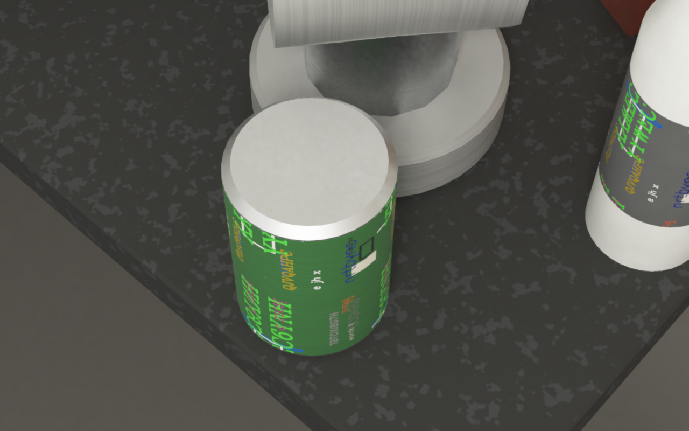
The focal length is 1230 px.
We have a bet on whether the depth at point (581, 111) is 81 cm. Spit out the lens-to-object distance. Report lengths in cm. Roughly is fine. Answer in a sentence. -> The distance between the lens and point (581, 111) is 67 cm.
